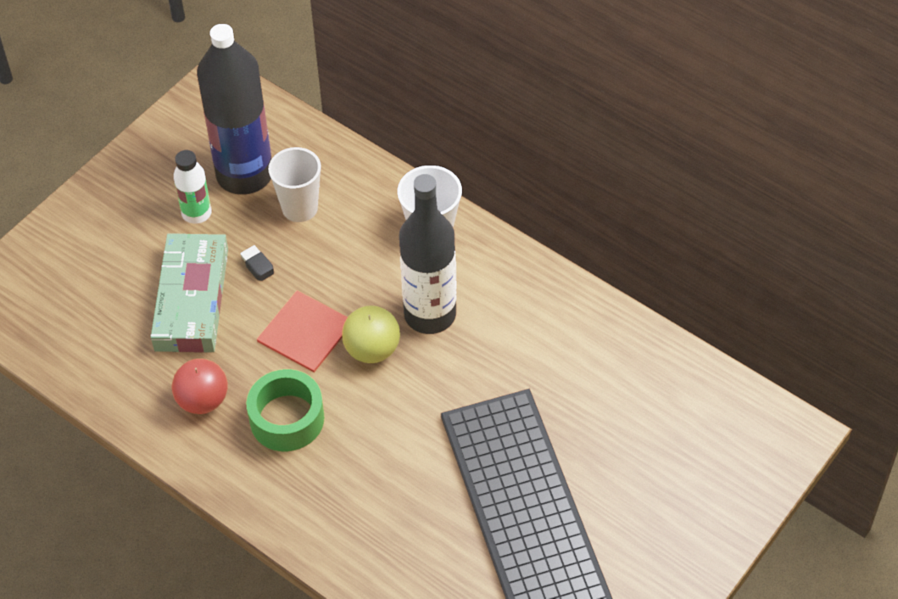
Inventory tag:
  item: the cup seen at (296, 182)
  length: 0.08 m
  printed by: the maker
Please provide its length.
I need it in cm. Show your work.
Physical size ≈ 8.0 cm (your figure)
There's nothing to calculate: the length is 8.0 cm.
